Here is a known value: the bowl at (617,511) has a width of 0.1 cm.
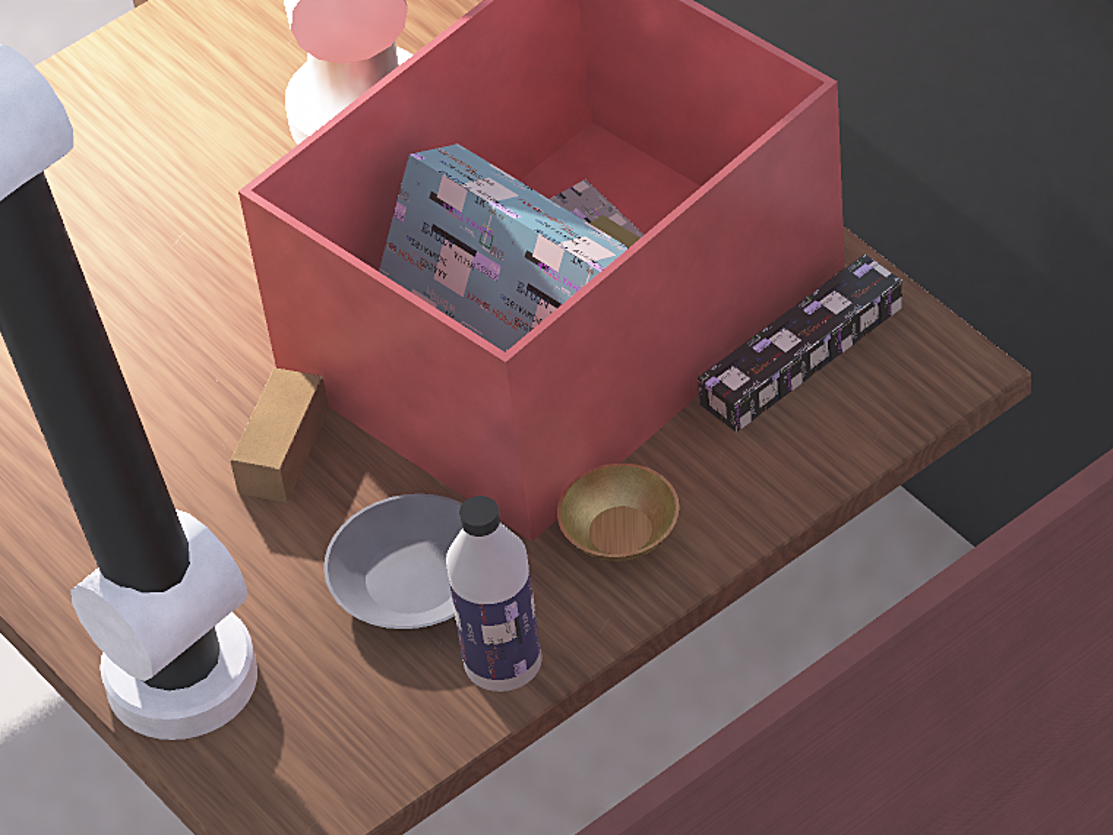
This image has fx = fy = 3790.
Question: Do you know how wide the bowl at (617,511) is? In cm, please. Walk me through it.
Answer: 0.1 cm can't be right, so I'll go by the picture.
Depth ≈ 311.1 cm
Edge pixels: (557, 512), (677, 512)
Size in pixels = 677 - 557 = 120 px
Physical size = depth × size in pixels / focal length = 311.1 × 120 / 3790 = 9.9 cm
